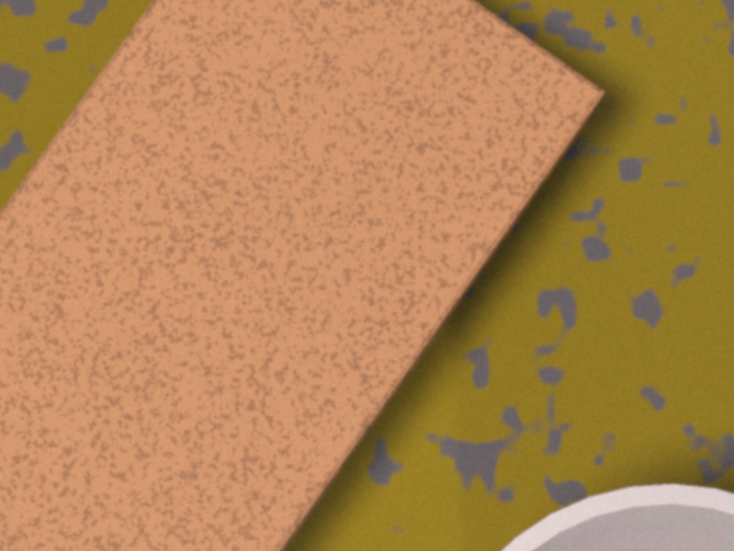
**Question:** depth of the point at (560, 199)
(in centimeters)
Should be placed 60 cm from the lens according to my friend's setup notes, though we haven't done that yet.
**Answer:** 62.4

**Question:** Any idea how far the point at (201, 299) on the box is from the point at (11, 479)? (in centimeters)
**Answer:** 4.3

